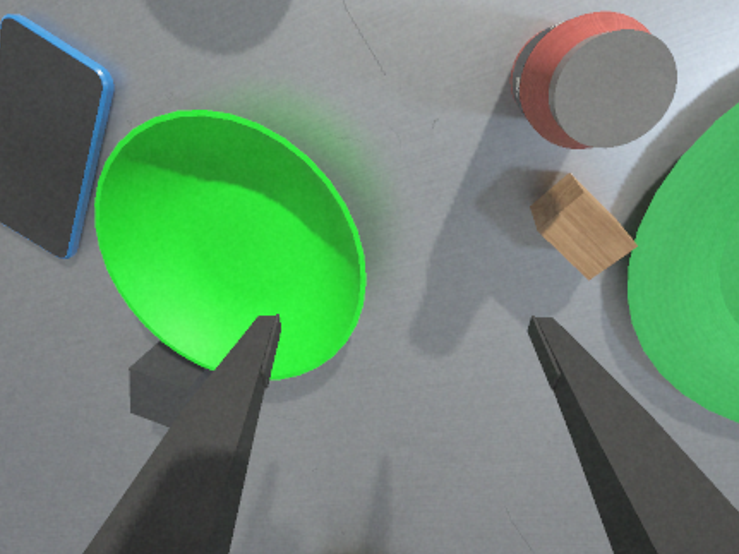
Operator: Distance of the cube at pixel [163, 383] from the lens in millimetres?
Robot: approx. 303 millimetres
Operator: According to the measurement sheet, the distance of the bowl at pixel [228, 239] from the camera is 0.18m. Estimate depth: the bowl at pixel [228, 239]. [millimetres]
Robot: 180 millimetres
